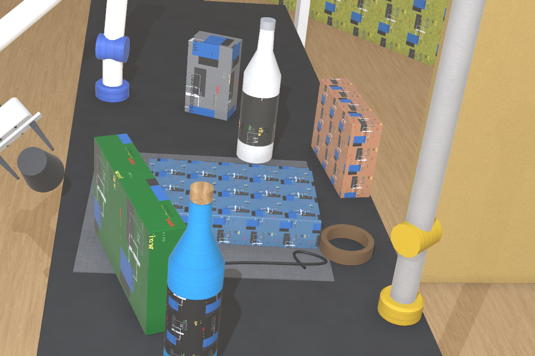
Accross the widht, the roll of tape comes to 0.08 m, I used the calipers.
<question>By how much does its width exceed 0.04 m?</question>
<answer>0.04 m</answer>
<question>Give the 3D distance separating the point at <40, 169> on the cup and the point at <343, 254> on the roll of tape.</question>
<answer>approximately 0.47 m</answer>
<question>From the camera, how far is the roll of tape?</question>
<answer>approximately 1.28 m</answer>
